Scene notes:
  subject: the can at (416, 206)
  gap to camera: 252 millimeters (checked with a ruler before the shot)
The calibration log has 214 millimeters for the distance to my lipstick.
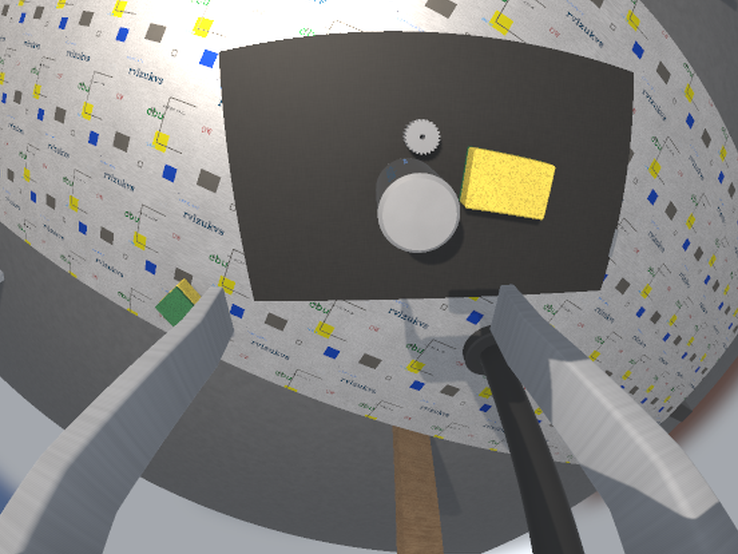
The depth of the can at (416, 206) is 252 millimeters.
